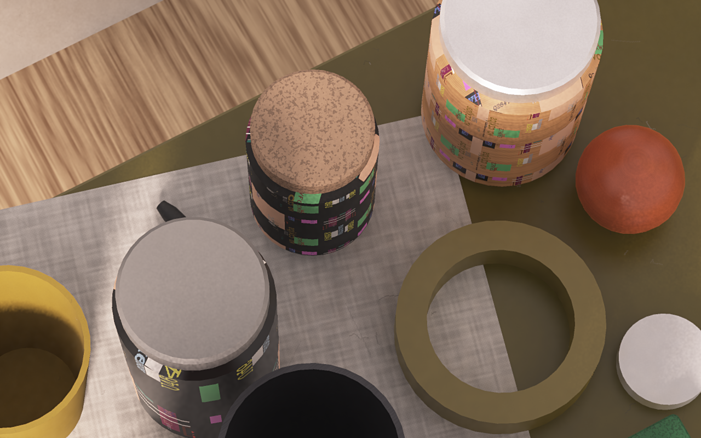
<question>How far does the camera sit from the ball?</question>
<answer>About 115 centimeters.</answer>
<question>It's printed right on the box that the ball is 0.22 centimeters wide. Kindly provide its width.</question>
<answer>It looks closer to 5.6 centimeters, so I'd double-check that 0.22 centimeters.</answer>
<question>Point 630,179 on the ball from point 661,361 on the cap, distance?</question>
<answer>9.7 centimeters</answer>
